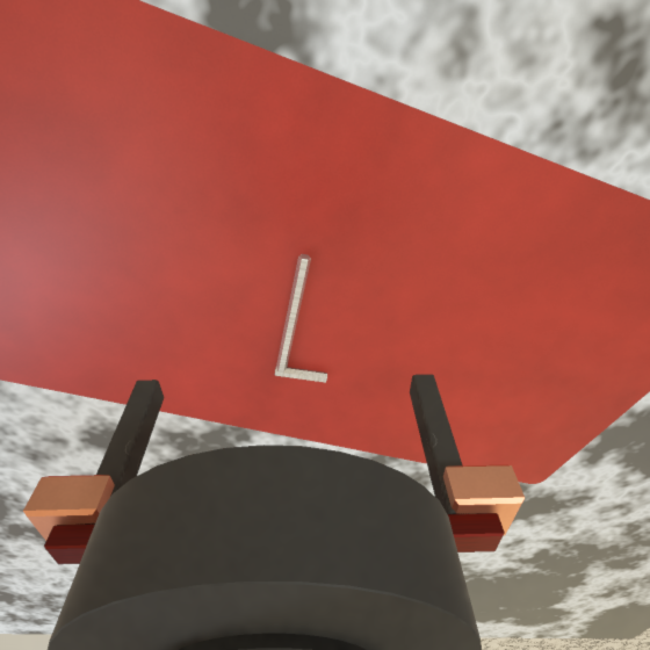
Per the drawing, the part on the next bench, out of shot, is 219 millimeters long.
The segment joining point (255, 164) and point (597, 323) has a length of 210 millimeters.
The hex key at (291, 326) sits 245 millimeters from the camera.
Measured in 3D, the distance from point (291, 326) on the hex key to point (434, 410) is 123 millimeters.
